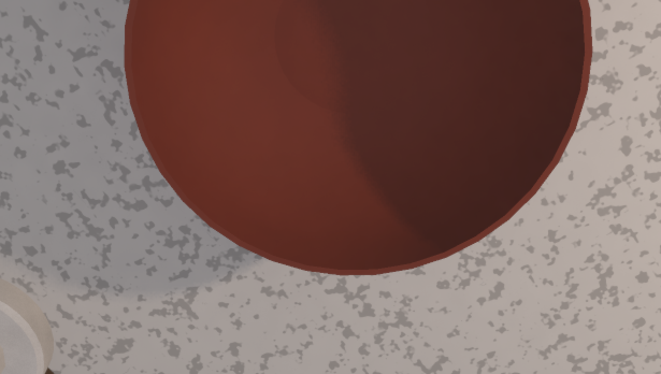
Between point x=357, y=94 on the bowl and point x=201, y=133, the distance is 3 inches.
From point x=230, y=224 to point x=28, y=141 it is 5 inches.
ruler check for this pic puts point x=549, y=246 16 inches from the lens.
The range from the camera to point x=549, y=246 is 16 inches.
